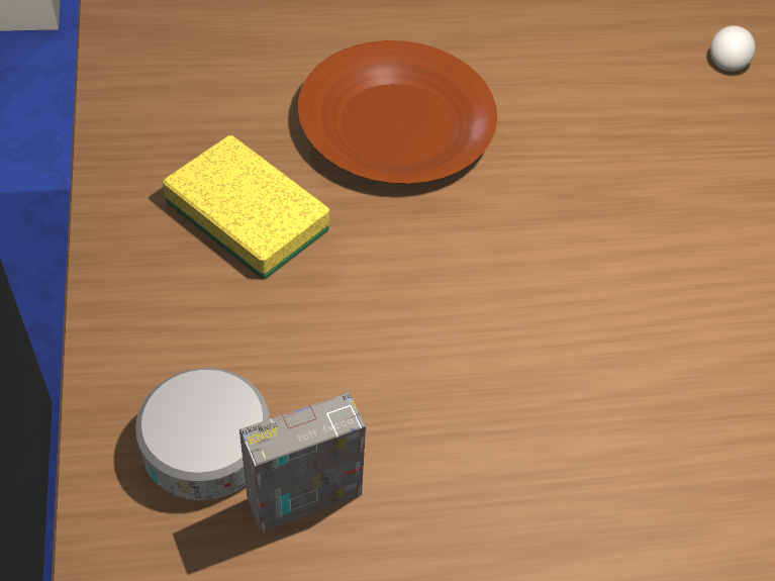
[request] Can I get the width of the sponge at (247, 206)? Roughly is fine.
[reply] 7 cm
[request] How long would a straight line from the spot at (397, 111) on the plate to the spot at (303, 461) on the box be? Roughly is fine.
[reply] 38 cm
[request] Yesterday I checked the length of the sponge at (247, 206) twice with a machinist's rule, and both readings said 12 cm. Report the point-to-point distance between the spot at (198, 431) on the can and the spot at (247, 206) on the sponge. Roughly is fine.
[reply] 21 cm
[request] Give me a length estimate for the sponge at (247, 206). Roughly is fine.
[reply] 12 cm
